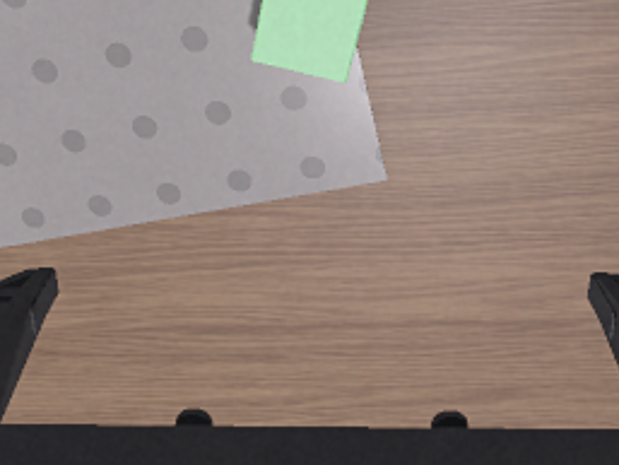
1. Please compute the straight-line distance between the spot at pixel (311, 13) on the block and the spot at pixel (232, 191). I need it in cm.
11
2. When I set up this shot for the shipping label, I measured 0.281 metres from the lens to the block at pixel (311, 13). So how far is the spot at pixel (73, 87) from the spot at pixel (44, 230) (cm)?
7.6
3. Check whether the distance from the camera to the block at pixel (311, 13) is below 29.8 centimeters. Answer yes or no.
Yes.
